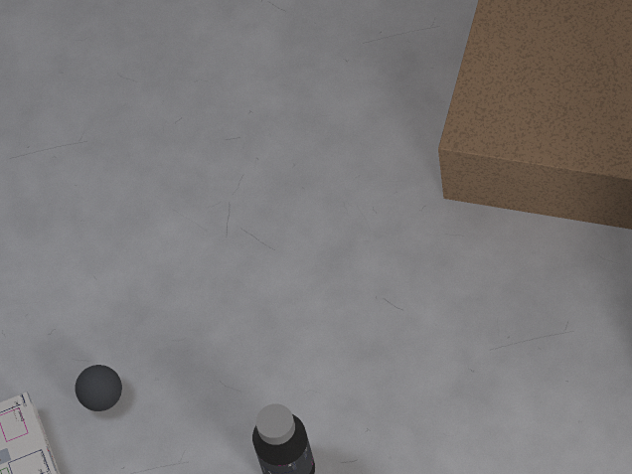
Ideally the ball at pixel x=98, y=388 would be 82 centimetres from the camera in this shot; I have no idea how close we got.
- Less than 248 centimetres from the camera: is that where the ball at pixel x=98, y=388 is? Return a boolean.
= true
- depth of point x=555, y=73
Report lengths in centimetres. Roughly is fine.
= 180
